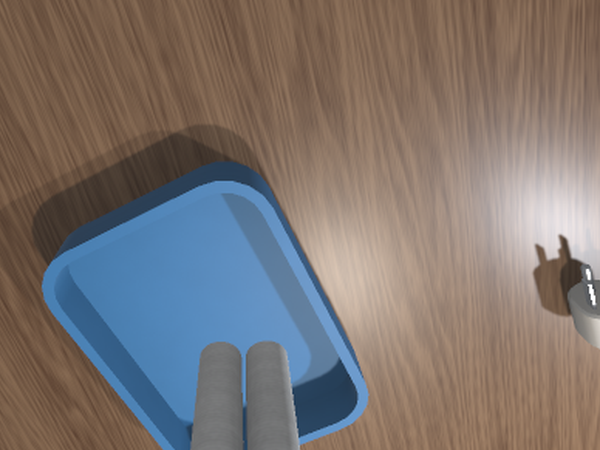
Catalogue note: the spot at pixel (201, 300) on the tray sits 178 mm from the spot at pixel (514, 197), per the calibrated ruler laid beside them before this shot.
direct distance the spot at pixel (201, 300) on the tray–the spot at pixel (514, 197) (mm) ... 178
